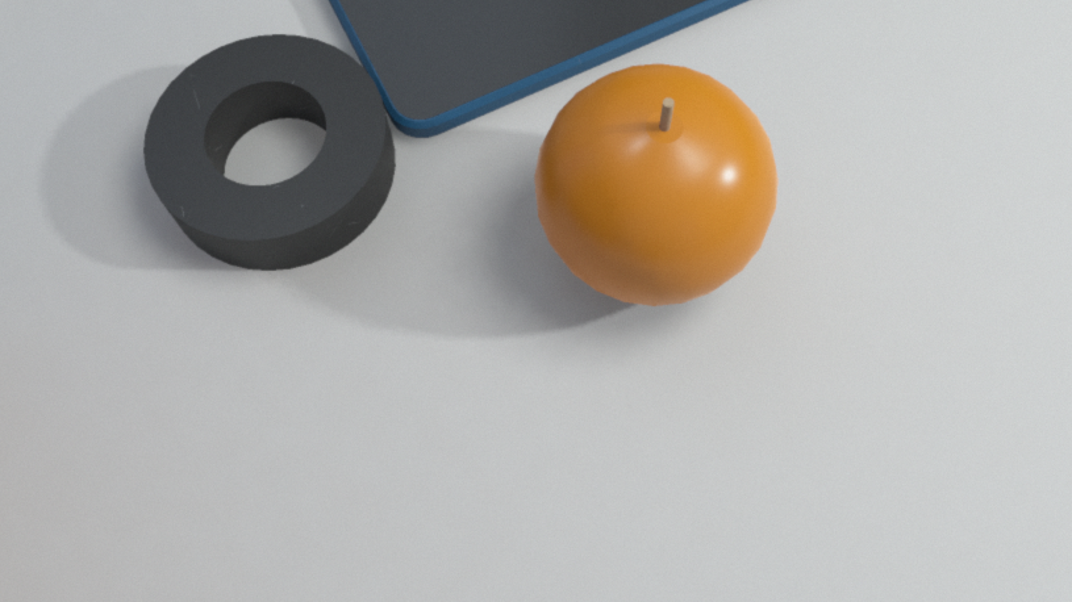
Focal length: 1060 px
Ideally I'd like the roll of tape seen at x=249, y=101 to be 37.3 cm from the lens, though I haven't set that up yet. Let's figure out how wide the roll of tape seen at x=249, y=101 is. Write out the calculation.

Distance ≈ 27.7 cm
Edge pixels: (156, 191), (385, 114)
Size in pixels = √((385 − 156)² + (191 − 114)²) = 242 px
Physical size = distance × size in pixels ÷ focal length = 27.7 × 242 ÷ 1060 = 6.3 cm
